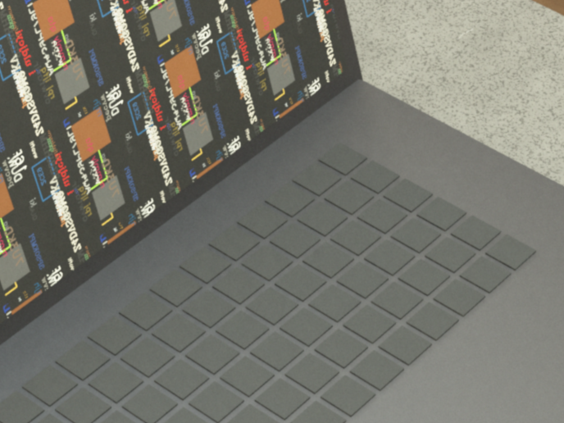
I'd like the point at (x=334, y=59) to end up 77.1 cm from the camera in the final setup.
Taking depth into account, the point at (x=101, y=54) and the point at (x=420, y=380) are 19.1 cm apart.
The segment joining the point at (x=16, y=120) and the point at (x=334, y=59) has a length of 19.5 cm.
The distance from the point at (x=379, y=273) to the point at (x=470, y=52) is 18.3 cm.
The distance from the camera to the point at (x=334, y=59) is 95.6 cm.
